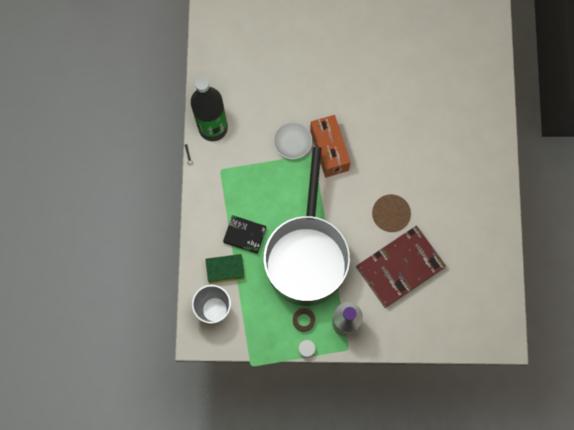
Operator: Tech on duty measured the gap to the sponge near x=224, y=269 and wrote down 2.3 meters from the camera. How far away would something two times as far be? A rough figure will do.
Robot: That comes to 4.6 meters.
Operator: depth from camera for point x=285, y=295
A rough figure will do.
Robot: It's 2.2 meters away.
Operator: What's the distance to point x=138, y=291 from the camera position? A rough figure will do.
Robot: Depth: 3 meters.
